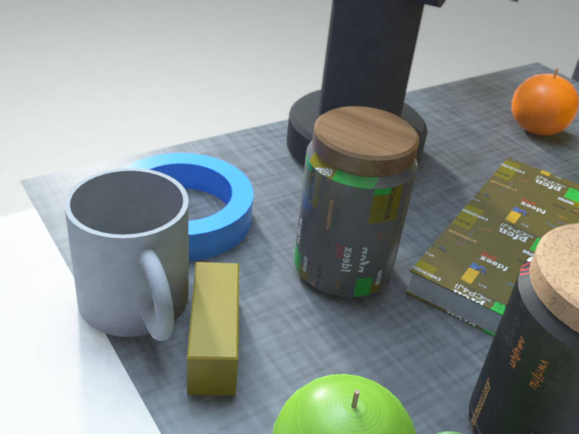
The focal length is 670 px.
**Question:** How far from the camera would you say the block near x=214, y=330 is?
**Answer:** 38 centimetres

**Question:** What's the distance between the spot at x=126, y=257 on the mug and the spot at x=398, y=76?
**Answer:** 28.3 centimetres

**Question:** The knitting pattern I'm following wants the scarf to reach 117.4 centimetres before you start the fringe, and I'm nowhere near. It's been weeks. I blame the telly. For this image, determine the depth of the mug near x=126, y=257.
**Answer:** 37.6 centimetres

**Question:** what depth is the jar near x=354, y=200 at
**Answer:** 40.5 centimetres

